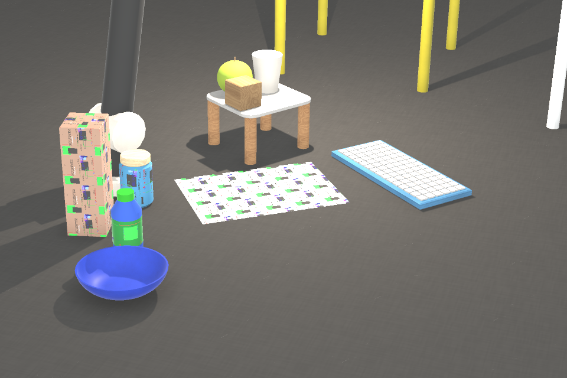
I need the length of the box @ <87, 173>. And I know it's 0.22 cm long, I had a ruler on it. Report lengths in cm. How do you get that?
0.22 cm can't be right, so I'll go by the picture.
Distance ≈ 187.4 cm
Opposite edges: (83, 112), (90, 236)
Apparent size = √((90 − 83)² + (236 − 112)²) = 124 px
Focal length ≈ 1050 px
True size = distance × apparent size ÷ focal length = 187.4 × 124 ÷ 1050 = 22.1 cm
